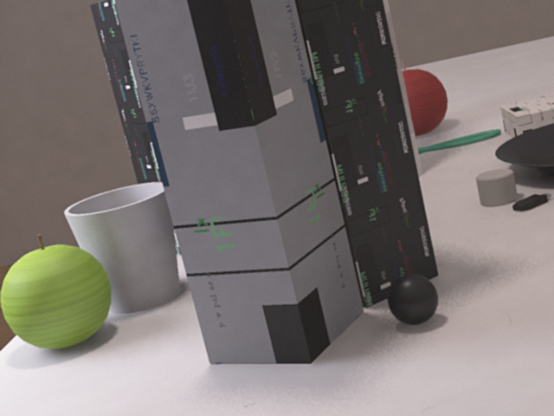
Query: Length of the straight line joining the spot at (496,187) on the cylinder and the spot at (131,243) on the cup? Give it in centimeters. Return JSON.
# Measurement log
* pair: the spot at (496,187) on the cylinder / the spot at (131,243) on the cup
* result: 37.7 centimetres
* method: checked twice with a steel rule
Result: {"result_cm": 37.7}
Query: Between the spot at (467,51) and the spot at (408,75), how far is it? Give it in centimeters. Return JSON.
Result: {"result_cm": 375.1}
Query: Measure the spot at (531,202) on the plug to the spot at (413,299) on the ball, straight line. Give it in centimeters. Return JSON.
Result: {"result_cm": 29.8}
